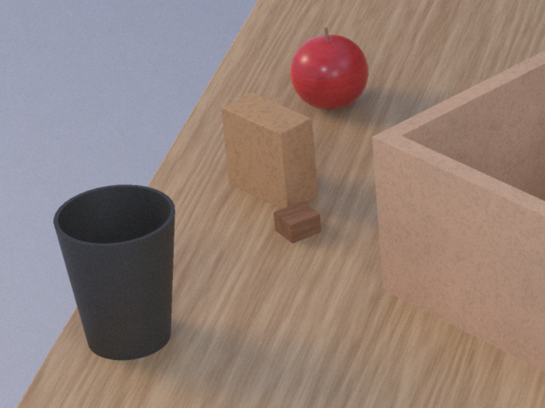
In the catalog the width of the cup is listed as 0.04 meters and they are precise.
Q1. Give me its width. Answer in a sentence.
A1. The stated value is 0.04 meters.

